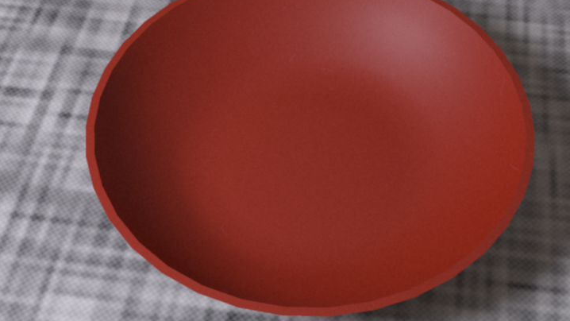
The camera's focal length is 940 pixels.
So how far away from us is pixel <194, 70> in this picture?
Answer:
Its depth is about 14.7 in.
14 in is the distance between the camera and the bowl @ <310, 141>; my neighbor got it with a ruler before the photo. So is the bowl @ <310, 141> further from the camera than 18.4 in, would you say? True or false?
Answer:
false
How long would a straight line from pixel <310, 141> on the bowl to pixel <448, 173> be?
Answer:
Straight line: 2.1 in.
